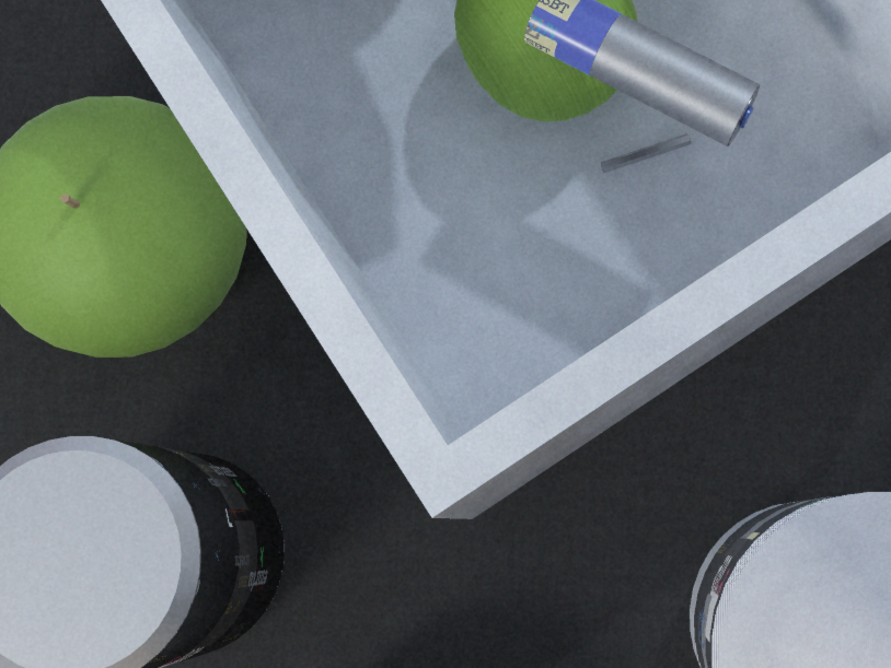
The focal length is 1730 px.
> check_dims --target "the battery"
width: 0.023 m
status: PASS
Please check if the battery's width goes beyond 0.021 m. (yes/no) yes
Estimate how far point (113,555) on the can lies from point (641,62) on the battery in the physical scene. 0.232 m
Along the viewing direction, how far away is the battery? 0.585 m
